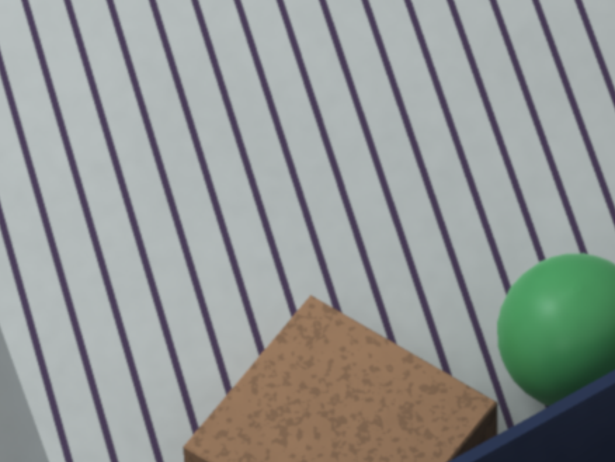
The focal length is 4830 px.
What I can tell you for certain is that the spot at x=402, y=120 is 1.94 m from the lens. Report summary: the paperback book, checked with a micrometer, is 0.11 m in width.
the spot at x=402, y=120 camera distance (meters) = 1.94
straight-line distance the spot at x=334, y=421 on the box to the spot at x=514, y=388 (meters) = 0.08
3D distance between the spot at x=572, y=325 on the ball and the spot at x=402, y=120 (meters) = 0.16
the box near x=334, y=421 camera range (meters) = 1.83
